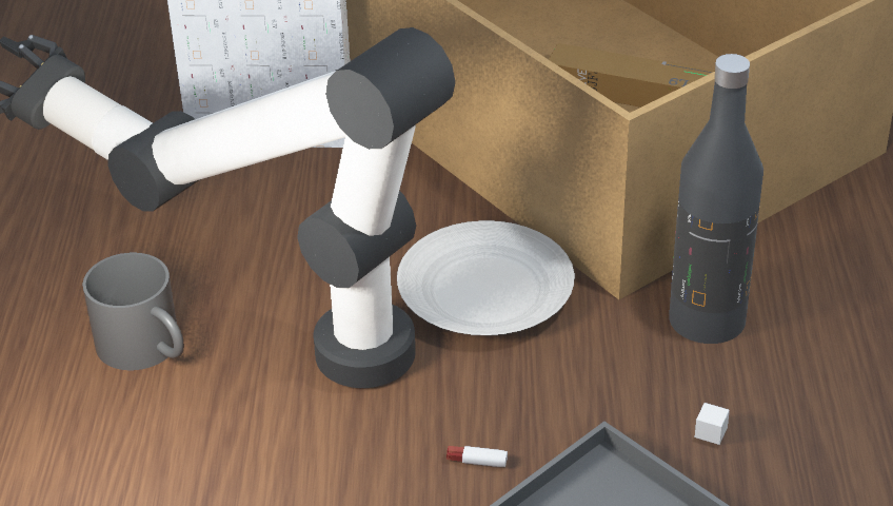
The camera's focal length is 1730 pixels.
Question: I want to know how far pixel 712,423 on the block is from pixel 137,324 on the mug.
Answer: about 0.55m

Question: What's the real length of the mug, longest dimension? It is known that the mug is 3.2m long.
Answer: About 0.12m, going by the photo. Is 3.2m a typo?

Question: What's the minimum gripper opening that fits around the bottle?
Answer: about 0.07m

